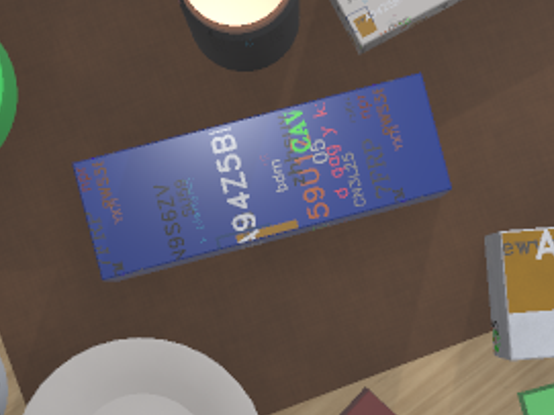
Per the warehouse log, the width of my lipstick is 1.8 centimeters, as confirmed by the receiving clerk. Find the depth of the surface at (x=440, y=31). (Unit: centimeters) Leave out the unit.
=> 99.2
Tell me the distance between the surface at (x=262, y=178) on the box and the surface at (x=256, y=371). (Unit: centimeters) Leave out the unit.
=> 12.5
